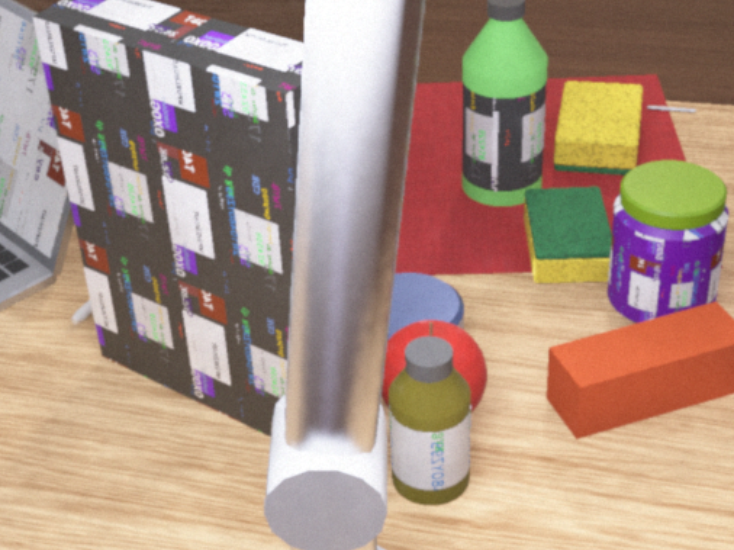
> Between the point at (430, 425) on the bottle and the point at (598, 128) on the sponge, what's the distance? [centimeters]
Around 45.3 centimetres
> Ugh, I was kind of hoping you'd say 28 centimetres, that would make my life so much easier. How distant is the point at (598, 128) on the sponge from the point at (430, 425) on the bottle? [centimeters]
Around 45.3 centimetres
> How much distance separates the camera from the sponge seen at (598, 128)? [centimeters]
Around 119.9 centimetres
